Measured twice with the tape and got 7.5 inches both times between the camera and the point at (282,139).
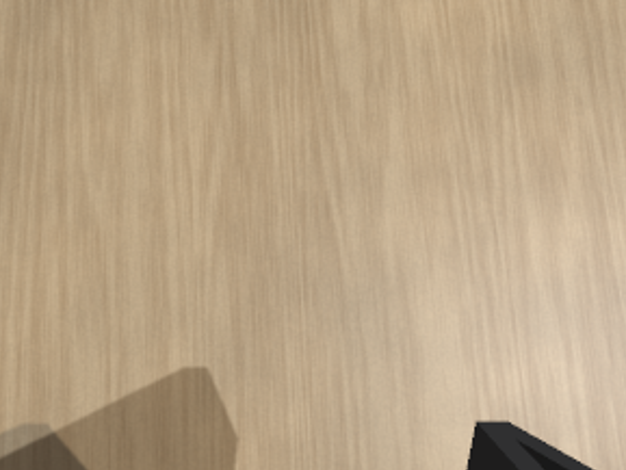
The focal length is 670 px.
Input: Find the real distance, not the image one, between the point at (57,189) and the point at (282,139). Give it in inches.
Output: 2.6
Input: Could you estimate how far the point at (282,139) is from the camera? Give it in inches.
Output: 7.5
